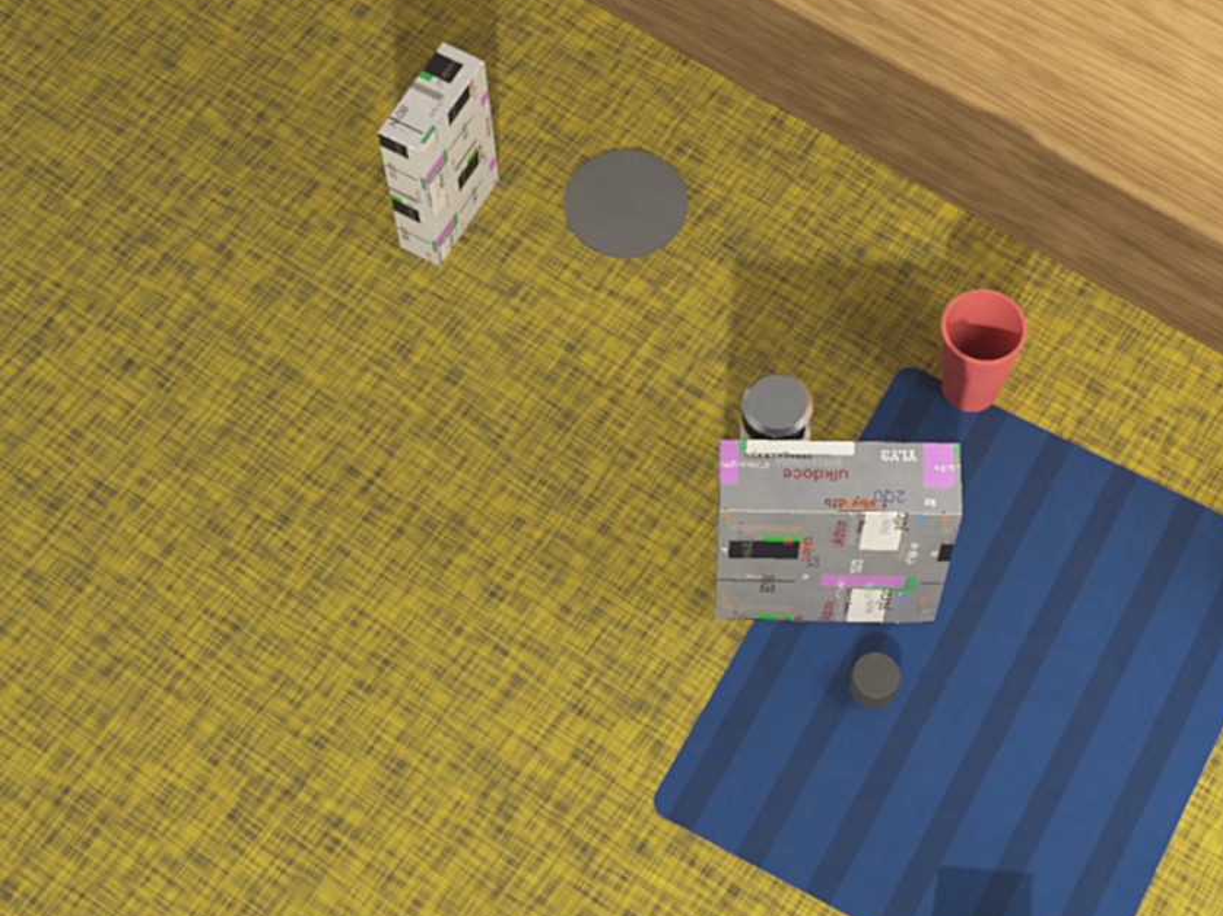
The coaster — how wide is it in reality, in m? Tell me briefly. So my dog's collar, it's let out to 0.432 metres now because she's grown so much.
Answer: The coaster has a width of 0.1 m.
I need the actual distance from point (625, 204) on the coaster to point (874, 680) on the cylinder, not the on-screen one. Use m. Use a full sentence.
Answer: The straight-line distance between point (625, 204) on the coaster and point (874, 680) on the cylinder is 0.47 m.
